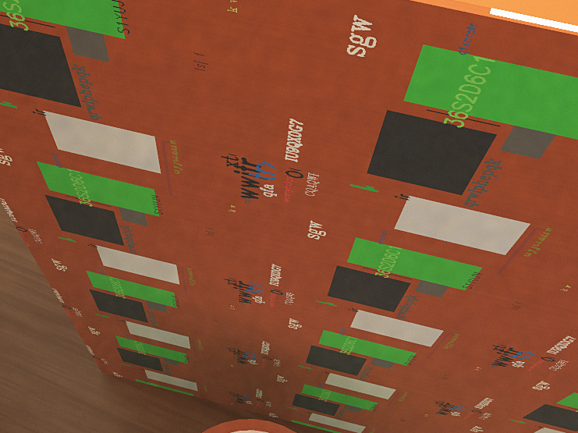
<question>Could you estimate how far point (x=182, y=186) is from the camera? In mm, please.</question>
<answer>Roughly 187 mm</answer>
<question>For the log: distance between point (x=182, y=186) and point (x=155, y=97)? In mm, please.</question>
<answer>Roughly 35 mm</answer>
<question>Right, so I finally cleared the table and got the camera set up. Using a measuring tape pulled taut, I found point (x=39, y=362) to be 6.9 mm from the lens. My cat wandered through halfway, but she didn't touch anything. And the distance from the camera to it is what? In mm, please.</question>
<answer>6.9 mm can't be right. It looks like about 396 mm.</answer>
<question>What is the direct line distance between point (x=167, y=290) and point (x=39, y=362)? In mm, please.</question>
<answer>Roughly 165 mm</answer>
